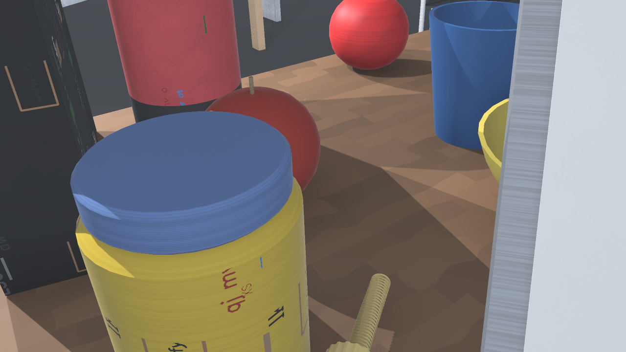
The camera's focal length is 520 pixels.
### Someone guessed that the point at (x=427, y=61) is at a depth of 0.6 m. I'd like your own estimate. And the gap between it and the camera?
0.557 m

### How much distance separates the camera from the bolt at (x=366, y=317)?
0.227 m

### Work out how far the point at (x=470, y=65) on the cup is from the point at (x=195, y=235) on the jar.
0.265 m

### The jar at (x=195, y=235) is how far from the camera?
0.143 m

